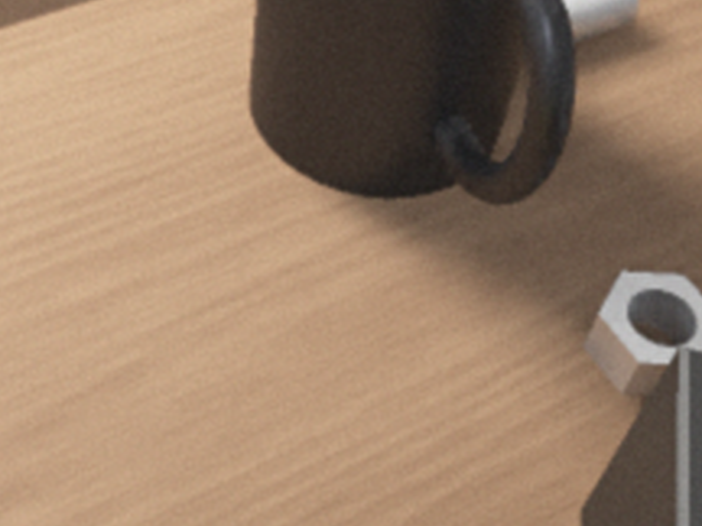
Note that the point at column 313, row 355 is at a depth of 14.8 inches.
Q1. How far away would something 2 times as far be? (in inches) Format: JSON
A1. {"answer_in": 29.6}

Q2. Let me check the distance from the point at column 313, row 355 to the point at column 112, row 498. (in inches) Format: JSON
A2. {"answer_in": 3.1}

